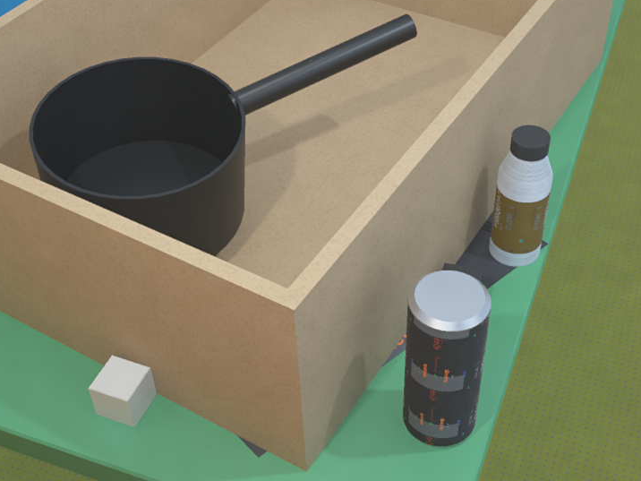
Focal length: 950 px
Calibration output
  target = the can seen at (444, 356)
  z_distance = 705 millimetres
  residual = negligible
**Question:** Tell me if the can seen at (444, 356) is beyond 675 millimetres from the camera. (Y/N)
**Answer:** Y

